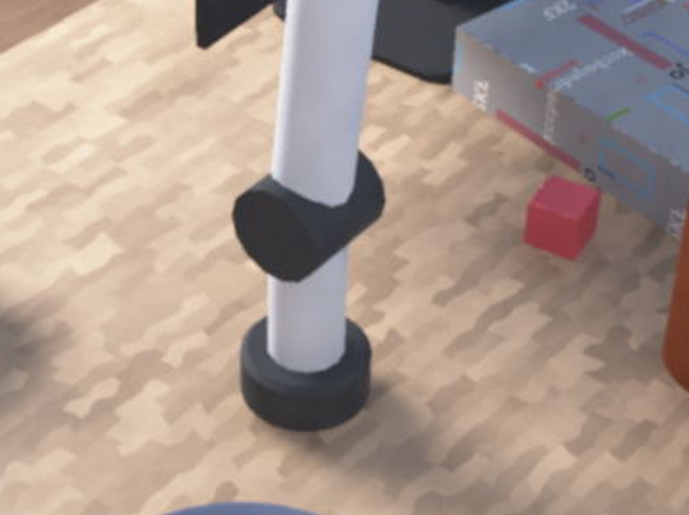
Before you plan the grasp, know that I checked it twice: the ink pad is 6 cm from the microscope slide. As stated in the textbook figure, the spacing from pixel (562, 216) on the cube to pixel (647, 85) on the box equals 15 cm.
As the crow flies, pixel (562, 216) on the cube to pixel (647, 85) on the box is 15 cm.
